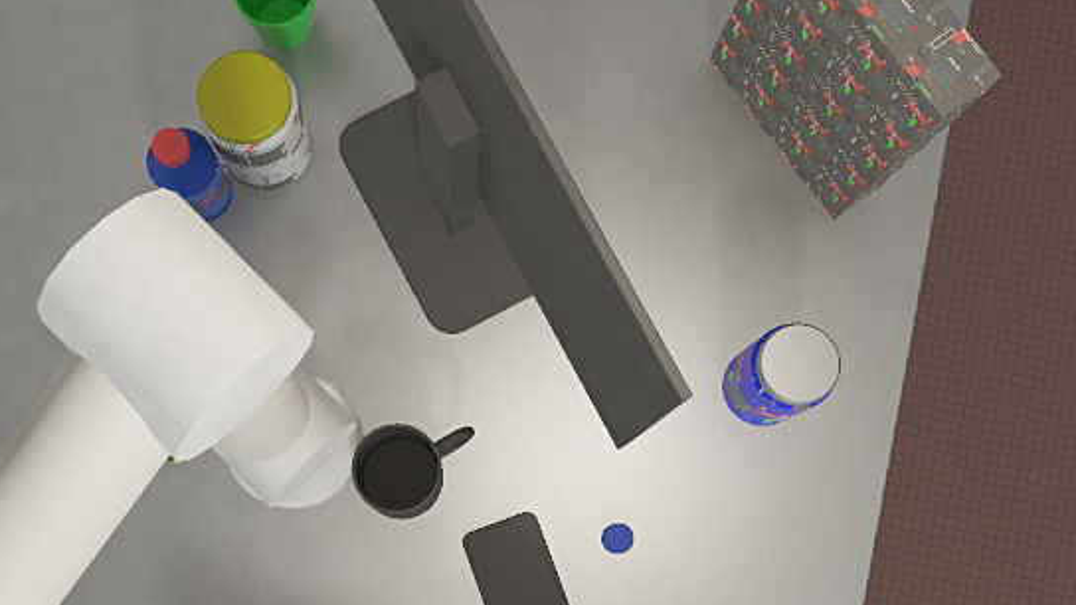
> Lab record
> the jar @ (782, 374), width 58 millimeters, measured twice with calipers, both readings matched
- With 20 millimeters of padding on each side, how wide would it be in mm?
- 98 millimeters.
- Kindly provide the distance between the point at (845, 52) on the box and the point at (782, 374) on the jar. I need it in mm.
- 210 millimeters.
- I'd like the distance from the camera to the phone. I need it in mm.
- 1045 millimeters.
